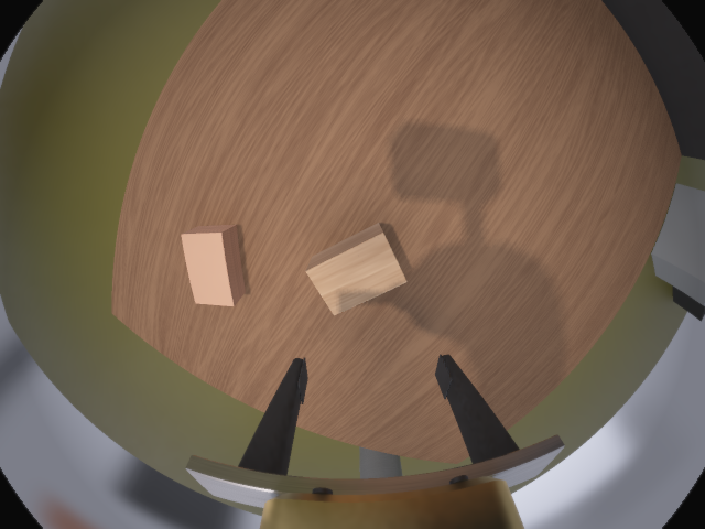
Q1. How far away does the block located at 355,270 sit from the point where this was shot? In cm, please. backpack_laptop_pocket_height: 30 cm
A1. The depth of the block located at 355,270 is 16.9 centimetres.

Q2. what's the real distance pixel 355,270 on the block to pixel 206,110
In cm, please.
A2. Measured point to point, pixel 355,270 on the block and pixel 206,110 are 17.6 centimetres apart.

